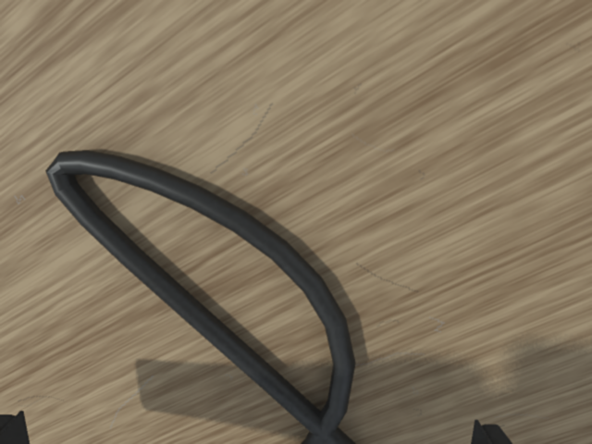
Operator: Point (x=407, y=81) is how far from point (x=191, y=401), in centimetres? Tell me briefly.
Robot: The vector from point (x=191, y=401) to point (x=407, y=81) has a length of 10.1 cm.
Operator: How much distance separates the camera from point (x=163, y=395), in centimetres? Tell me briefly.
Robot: Along the camera's viewing axis, point (x=163, y=395) is 11.1 cm out.
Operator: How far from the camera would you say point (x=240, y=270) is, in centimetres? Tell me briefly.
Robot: The depth of point (x=240, y=270) is 9.7 cm.
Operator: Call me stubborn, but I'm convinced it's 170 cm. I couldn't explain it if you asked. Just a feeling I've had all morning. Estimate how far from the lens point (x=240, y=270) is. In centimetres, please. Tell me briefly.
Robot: The range from the camera to point (x=240, y=270) is 9.7 cm.
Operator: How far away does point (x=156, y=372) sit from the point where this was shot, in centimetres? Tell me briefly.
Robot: Relative to the camera, point (x=156, y=372) sits at a depth of 10.9 cm.
